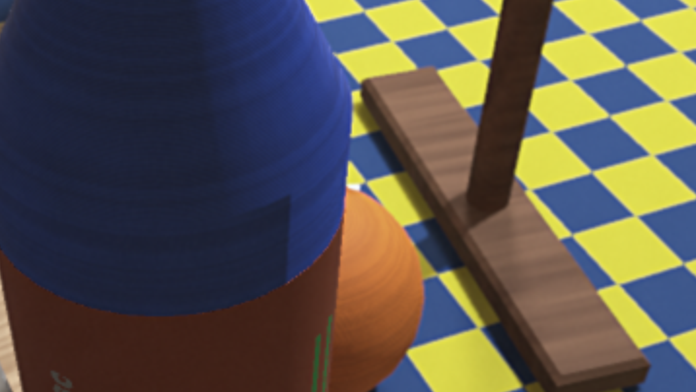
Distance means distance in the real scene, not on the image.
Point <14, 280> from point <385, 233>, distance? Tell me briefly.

Straight line: 5.2 inches.

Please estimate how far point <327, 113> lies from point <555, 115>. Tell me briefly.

Roughly 11 inches in a straight line.

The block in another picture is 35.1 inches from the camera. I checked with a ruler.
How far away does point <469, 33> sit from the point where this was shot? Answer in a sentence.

I'd say 19.7 inches.

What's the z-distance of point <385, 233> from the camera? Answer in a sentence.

The camera is 12.4 inches from point <385, 233>.

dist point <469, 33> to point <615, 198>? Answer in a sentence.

The distance is about 4.4 inches.

